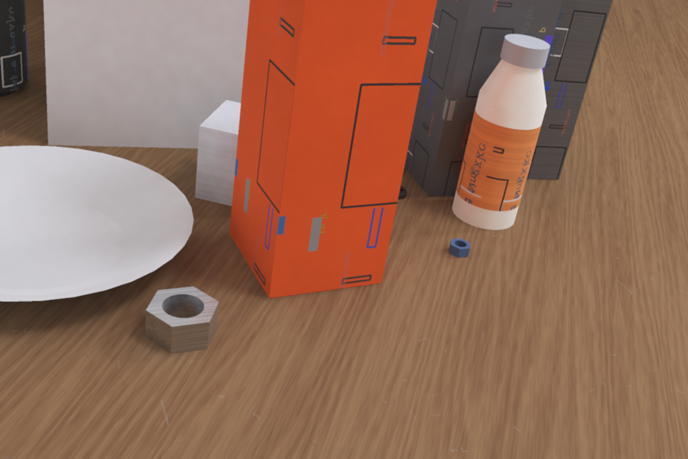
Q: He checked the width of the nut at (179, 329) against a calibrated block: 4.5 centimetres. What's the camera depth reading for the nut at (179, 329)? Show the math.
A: Physical size ≈ 4.5 cm, as given
Edge pixels: (145, 318), (216, 321)
Size in the image = sqrt((216 - 145)^2 + (321 - 318)^2) = 71 px
Focal length ≈ 840 px
Depth = focal length * physical size / size in the image = 840 * 4.5 / 71 = 53.2 cm
